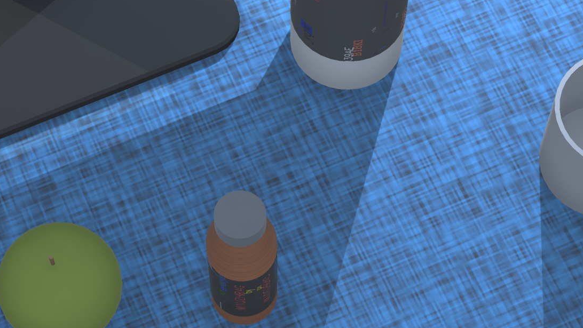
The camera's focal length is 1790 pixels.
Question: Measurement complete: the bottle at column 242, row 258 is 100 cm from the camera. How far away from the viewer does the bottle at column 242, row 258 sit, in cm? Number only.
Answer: 100

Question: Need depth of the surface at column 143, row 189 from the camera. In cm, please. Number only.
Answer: 112.5

